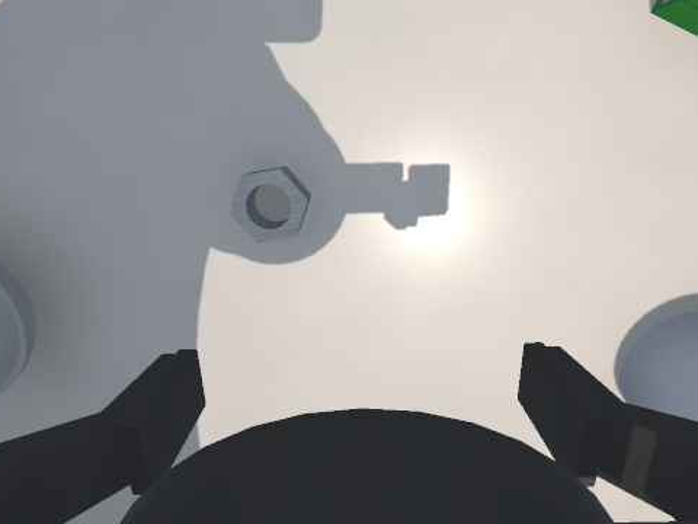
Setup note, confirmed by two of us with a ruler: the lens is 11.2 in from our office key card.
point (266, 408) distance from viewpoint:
9.4 in
